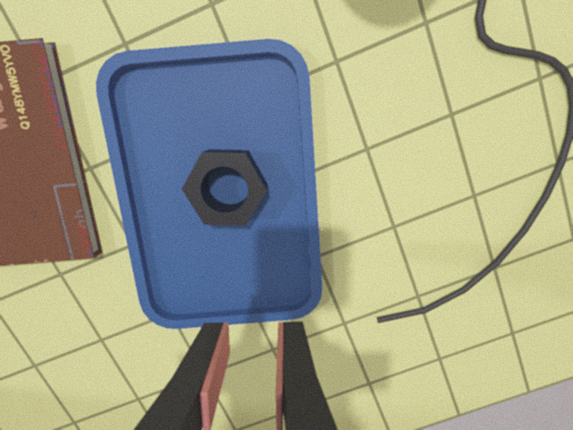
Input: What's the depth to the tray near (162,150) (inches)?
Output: 8
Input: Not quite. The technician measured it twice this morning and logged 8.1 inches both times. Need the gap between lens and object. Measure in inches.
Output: 8.1
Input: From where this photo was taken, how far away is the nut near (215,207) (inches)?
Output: 7.8
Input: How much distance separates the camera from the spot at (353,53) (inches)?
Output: 7.8
